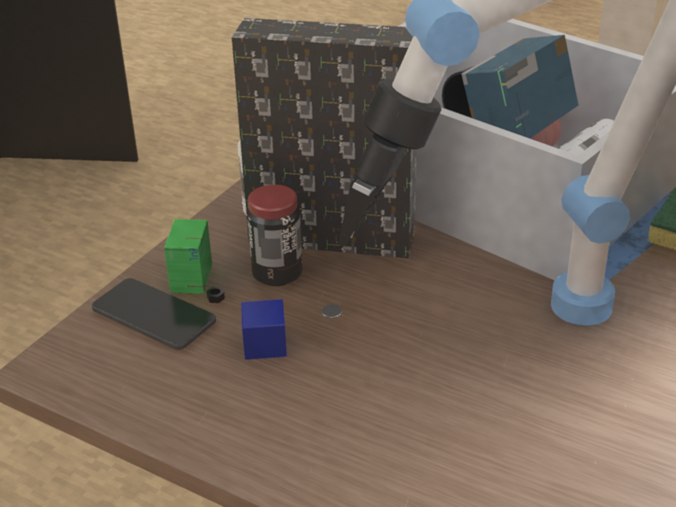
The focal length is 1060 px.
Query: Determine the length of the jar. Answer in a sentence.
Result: I'd say 124 millimetres.
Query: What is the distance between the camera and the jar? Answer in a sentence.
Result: It's roughly 1250 millimetres from the lens.
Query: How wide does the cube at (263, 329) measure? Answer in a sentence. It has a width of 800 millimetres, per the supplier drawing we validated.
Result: Roughly 46 millimetres. The 800 millimetres figure must have the wrong number or unit.
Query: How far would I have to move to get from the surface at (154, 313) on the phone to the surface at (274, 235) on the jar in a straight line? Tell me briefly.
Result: Around 168 millimetres.
